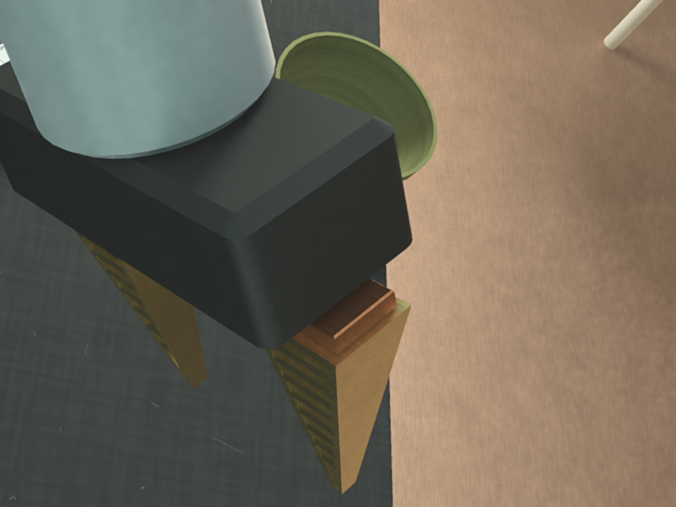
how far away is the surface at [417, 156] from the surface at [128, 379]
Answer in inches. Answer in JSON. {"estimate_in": 10.7}
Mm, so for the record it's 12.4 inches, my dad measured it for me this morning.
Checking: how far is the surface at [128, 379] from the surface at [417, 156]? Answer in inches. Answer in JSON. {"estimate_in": 12.4}
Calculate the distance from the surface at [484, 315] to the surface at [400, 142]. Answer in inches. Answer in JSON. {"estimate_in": 39.3}
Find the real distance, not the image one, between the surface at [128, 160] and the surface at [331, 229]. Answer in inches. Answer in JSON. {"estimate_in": 2.4}
